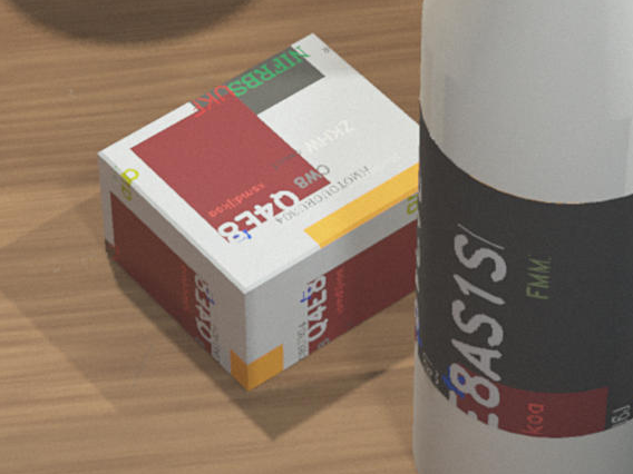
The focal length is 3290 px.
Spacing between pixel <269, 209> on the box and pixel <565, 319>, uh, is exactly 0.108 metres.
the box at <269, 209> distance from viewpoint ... 0.789 metres.
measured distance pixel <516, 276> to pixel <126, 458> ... 0.132 metres.
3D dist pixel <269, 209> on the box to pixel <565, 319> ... 0.108 metres.
